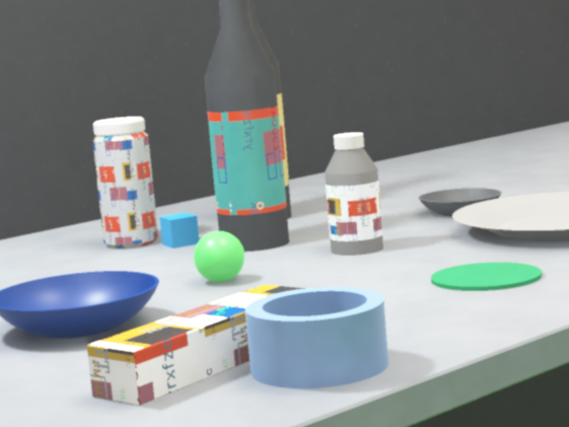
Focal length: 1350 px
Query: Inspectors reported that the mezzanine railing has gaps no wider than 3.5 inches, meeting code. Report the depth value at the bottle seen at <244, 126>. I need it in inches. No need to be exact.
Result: 56 inches
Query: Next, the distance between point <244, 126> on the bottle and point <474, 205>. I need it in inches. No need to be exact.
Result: 11 inches
